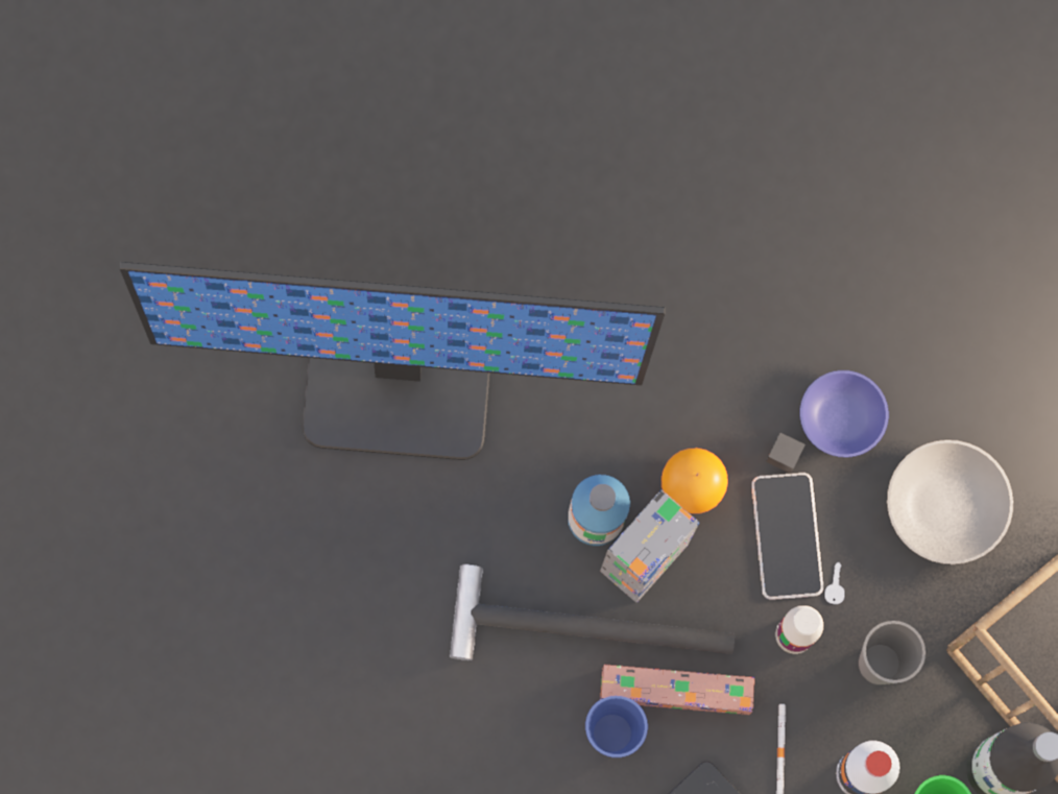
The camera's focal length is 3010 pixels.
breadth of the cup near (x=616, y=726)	0.08 m
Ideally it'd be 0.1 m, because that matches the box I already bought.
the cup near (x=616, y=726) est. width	0.08 m
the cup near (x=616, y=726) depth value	3.57 m
